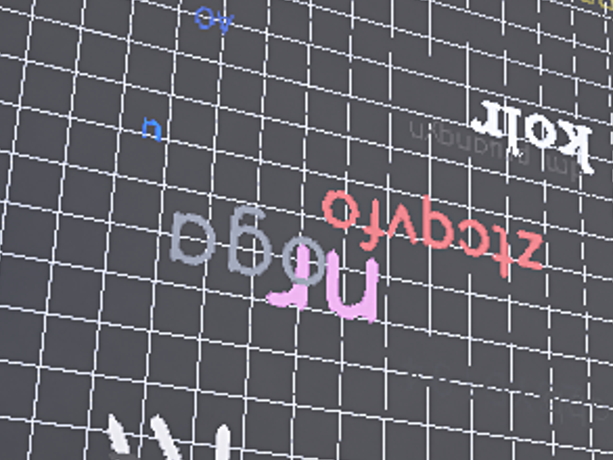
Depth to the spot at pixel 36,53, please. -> 20.4cm
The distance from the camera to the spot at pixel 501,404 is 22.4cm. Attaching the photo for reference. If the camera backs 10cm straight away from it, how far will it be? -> 32.4cm
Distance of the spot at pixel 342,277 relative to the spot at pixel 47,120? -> 6.8cm
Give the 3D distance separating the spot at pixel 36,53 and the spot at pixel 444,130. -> 9.3cm
